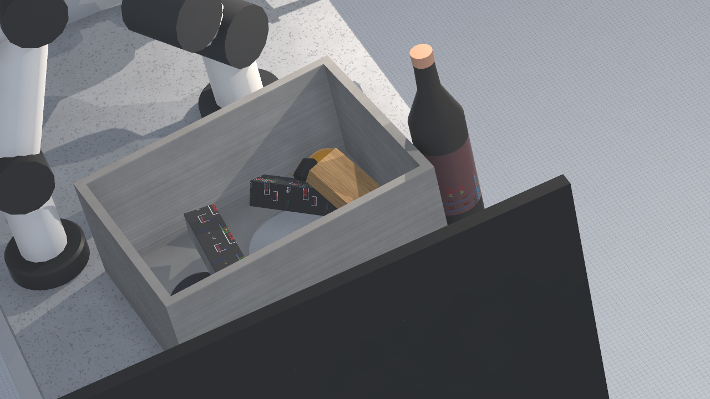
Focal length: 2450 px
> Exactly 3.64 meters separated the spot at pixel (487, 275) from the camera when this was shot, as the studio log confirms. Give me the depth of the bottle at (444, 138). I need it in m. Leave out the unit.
3.95
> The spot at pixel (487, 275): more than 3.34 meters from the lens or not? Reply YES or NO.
YES.
